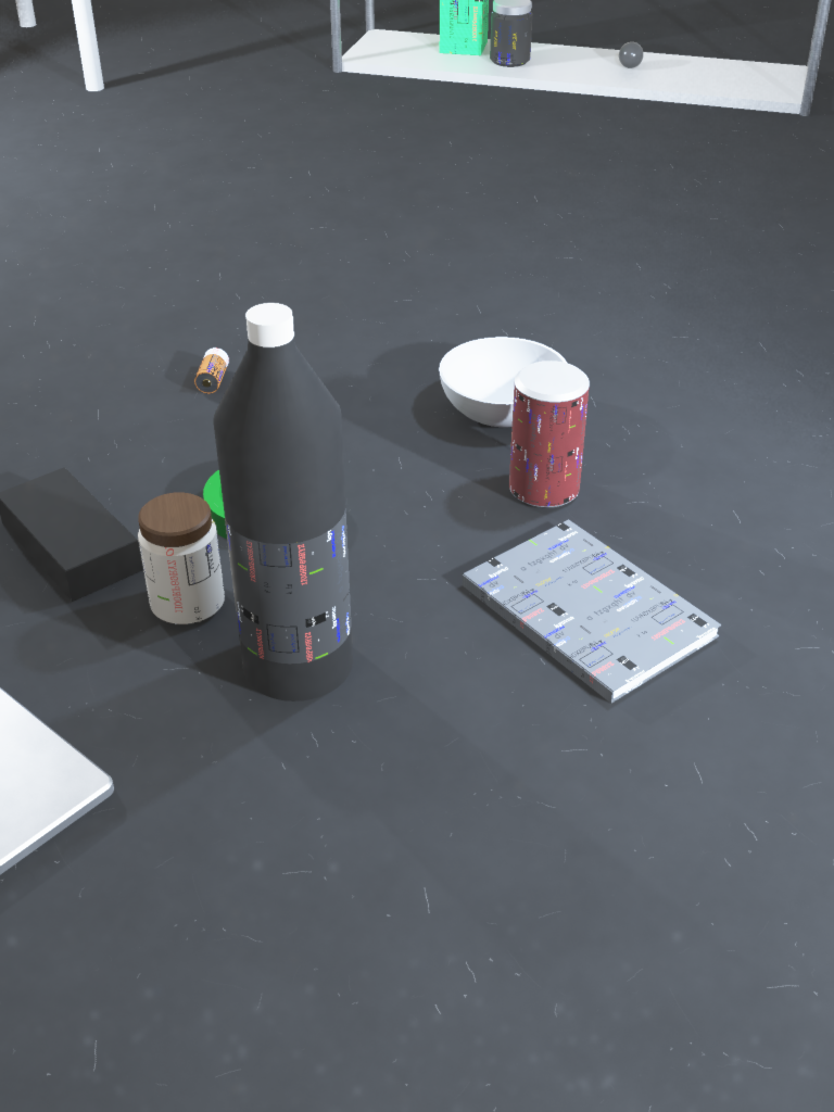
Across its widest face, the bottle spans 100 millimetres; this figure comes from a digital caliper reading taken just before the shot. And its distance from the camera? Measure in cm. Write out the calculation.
Physical span ≈ 10.0 cm (as stated)
Edge pixels: (224, 509), (344, 494)
Span in pixels = √((344 - 224)² + (509 - 494)²) = 121 px
Focal length ≈ 1300 px
Distance from the camera = focal length × physical span / span in pixels = 1300 × 10.0 / 121 = 107.4 cm
